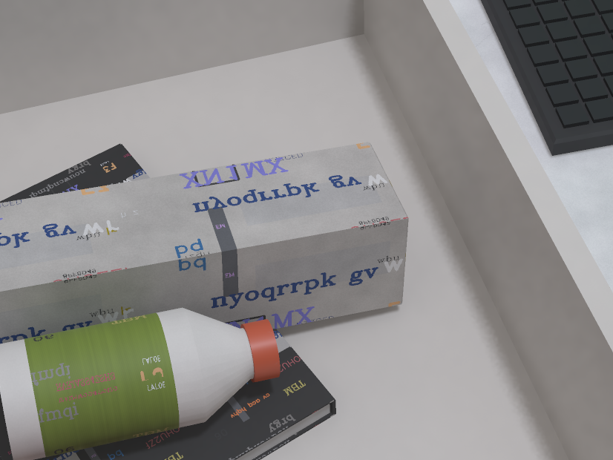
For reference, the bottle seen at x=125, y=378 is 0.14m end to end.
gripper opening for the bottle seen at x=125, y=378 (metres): 0.059
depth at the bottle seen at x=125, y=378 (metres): 0.672
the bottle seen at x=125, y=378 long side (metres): 0.14
